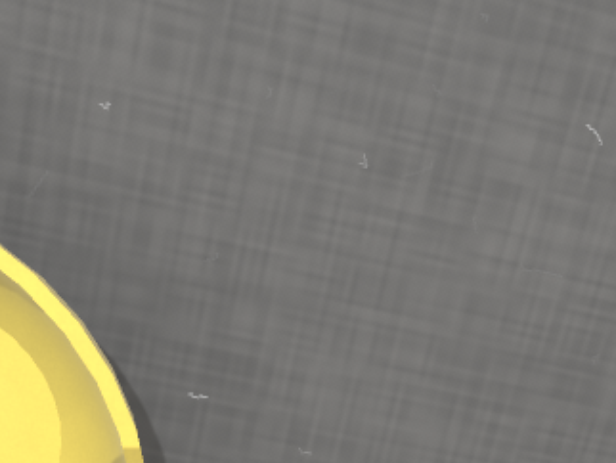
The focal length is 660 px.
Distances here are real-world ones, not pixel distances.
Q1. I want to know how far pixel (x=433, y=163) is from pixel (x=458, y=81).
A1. 1.8 cm.

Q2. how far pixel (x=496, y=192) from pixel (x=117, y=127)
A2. 8.3 cm.

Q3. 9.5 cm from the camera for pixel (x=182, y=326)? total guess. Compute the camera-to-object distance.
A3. 15.1 cm.

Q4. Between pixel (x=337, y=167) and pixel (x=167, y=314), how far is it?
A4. 5 cm.

